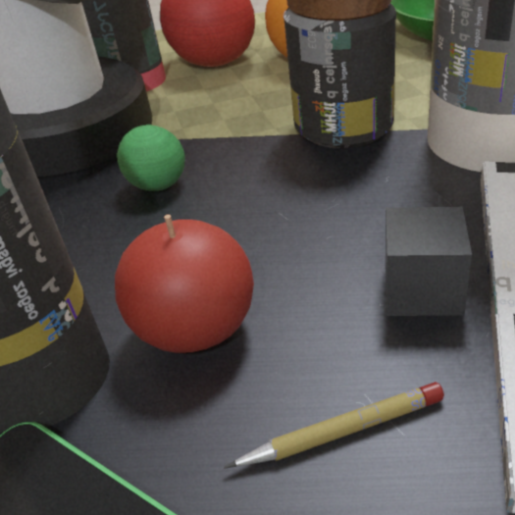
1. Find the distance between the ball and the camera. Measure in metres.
Depth: 0.373 meters.
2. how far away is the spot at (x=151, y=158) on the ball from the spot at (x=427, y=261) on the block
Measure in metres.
Just about 0.185 meters.
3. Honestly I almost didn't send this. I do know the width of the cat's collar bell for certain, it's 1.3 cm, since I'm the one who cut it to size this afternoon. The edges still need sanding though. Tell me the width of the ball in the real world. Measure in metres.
Around 0.038 meters across.
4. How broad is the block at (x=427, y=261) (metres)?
It measures about 0.038 meters.
